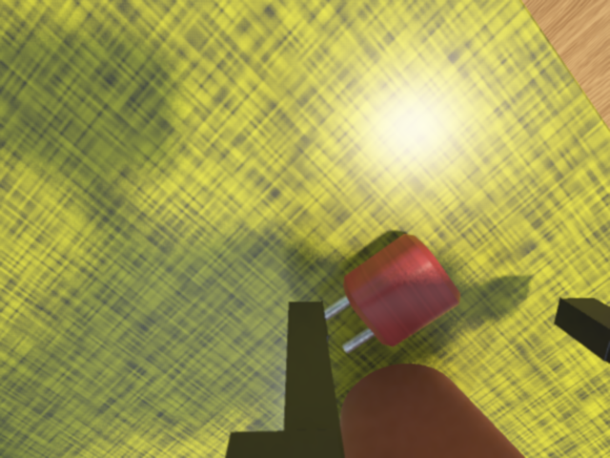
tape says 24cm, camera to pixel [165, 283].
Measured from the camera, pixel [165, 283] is 24cm away.
